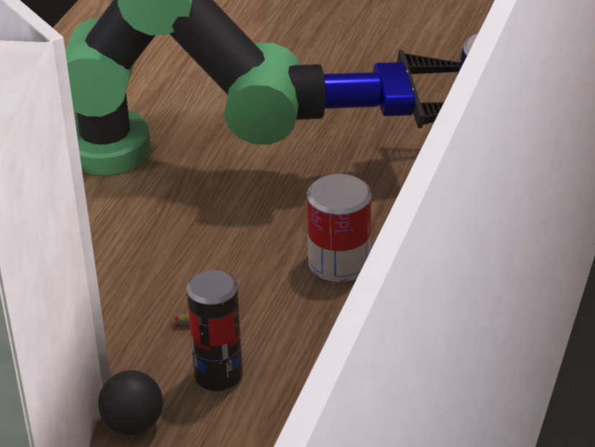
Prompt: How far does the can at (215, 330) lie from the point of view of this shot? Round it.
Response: 1.5 metres.

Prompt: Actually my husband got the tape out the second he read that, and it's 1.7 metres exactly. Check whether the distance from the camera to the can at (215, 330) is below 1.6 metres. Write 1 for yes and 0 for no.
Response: 0

